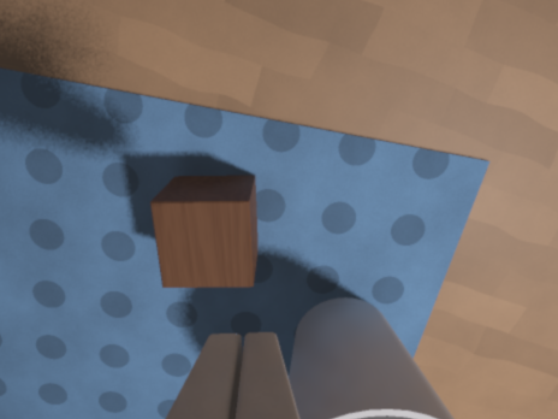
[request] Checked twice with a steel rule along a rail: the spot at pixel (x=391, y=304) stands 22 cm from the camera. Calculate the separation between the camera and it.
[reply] 22 cm.
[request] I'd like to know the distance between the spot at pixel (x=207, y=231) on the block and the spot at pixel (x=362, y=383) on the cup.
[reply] 8.6 cm
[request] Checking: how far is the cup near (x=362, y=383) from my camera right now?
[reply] Depth: 14.6 cm.
